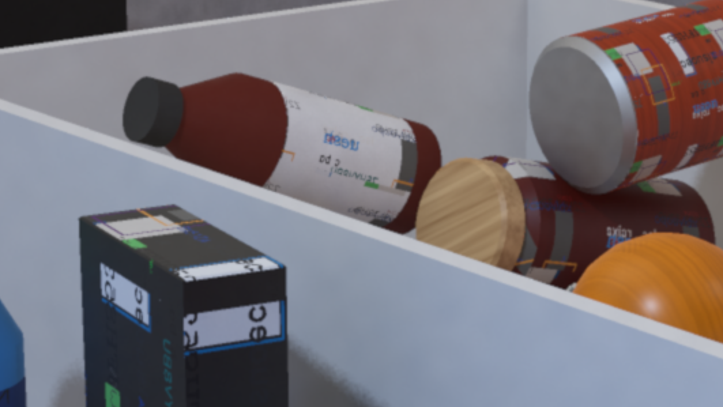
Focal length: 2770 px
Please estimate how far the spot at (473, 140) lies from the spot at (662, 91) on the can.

About 29 cm

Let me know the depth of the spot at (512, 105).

About 154 cm

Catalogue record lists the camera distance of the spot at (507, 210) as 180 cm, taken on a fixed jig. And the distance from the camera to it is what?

180 cm

